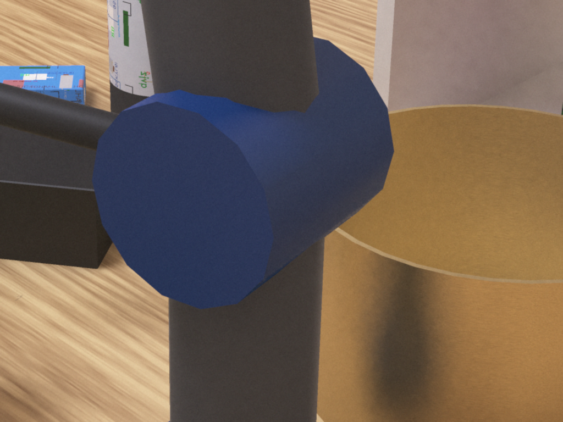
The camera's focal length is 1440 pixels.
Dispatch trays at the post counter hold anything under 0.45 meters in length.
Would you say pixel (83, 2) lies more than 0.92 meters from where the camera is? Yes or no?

yes

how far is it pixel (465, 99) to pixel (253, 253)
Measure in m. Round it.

Roughly 0.56 meters.

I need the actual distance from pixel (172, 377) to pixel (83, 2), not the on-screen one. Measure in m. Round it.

Roughly 0.74 meters in a straight line.

